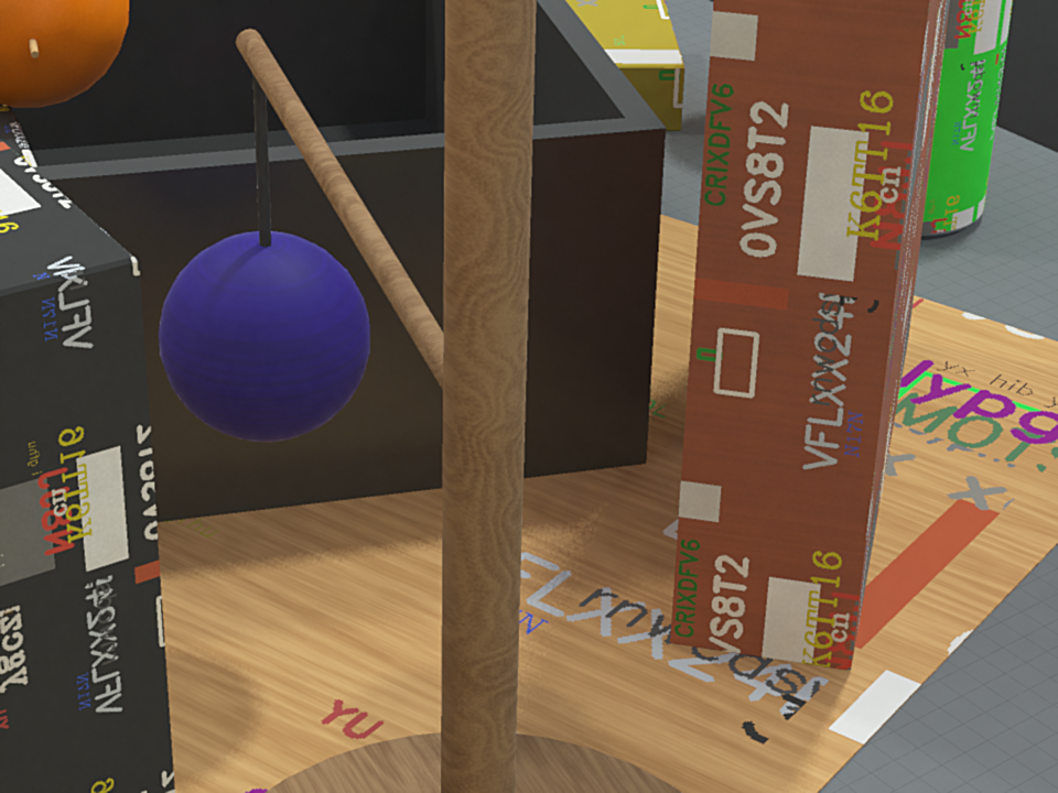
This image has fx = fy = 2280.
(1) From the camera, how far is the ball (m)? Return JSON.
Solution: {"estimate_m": 0.587}
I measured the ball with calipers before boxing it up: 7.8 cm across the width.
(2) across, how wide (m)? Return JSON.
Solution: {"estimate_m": 0.078}
